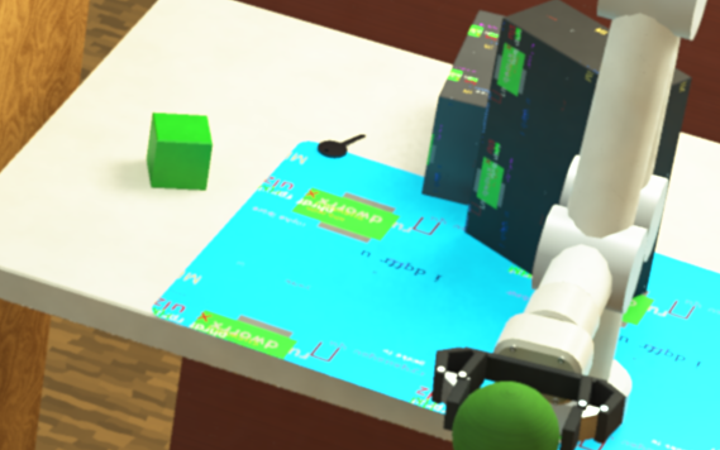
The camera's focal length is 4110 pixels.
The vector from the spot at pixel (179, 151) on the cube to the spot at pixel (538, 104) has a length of 0.3 m.
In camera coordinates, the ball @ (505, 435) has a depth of 2.7 m.
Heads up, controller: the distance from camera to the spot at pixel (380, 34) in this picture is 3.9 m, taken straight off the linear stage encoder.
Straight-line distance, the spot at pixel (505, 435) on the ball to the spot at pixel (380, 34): 1.2 m.
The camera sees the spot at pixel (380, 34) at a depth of 3.9 m.
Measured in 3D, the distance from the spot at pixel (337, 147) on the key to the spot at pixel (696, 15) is 0.6 m.
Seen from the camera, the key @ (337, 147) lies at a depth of 3.5 m.
